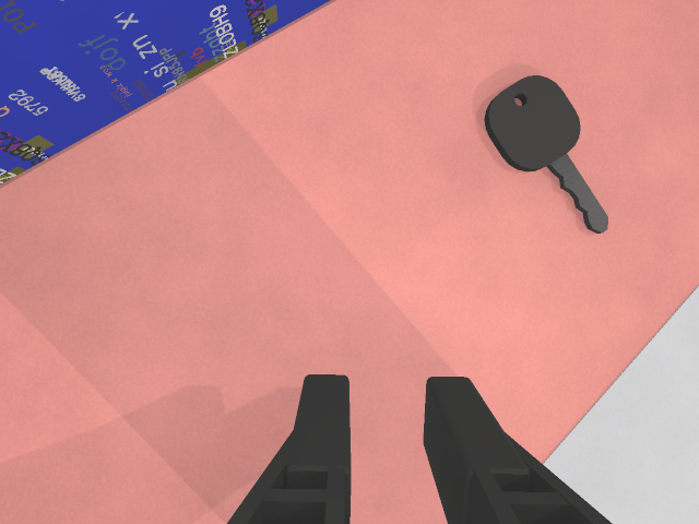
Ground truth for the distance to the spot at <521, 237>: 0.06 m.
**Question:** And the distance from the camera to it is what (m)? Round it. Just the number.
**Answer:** 0.06

